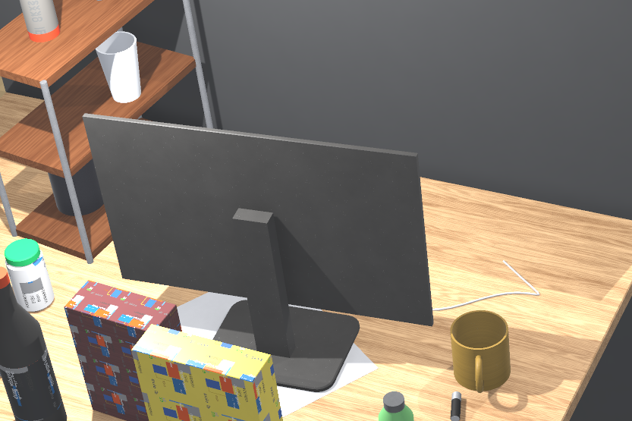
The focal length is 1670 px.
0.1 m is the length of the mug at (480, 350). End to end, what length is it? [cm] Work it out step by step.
Actual size = 10.0 cm (as stated)
So the length is 10.0 cm.
